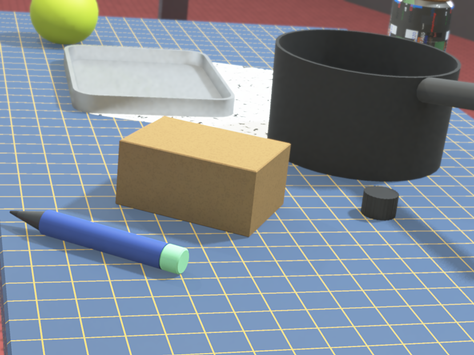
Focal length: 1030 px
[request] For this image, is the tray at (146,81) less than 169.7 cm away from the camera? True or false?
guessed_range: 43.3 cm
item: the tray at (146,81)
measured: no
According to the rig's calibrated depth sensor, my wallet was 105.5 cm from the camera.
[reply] True.
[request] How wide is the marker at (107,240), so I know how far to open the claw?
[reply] 1.8 cm.
